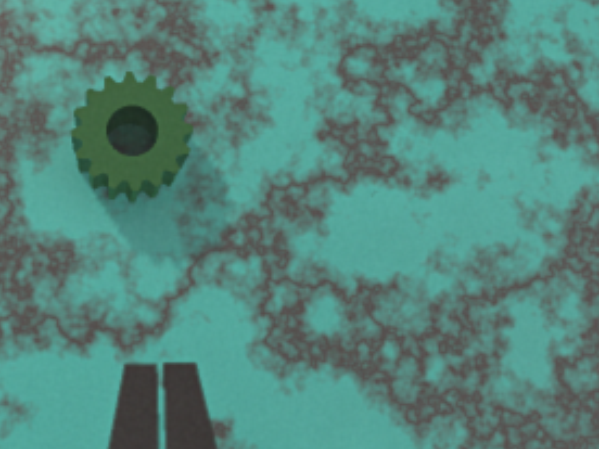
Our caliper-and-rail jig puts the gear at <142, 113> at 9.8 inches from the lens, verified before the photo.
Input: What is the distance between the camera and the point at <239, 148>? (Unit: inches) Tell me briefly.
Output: Depth: 10.7 inches.
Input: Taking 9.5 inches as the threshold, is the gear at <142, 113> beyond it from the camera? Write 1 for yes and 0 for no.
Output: 1
